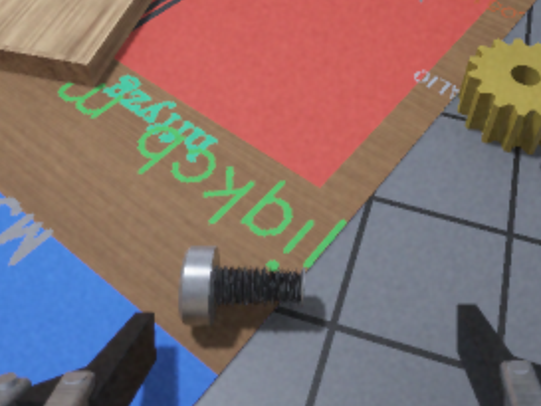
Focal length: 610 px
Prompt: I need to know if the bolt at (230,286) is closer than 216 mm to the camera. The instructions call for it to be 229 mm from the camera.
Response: yes

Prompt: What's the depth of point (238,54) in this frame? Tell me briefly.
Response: Around 265 mm.

